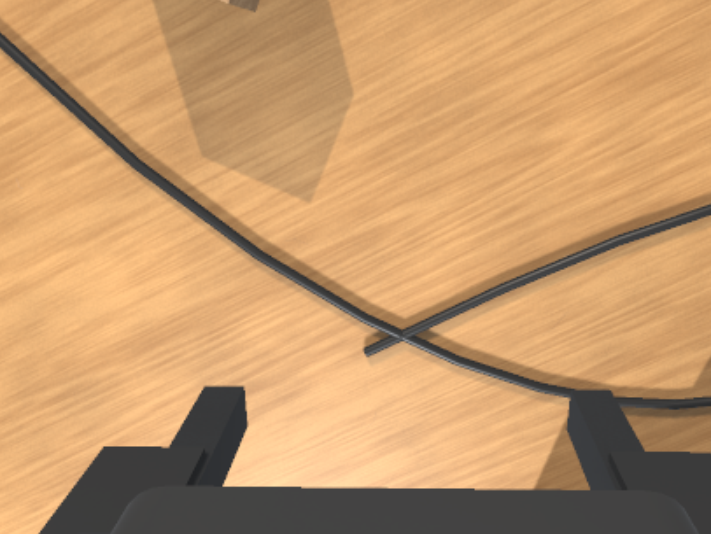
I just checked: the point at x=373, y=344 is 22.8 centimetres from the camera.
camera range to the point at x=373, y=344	22.8 centimetres
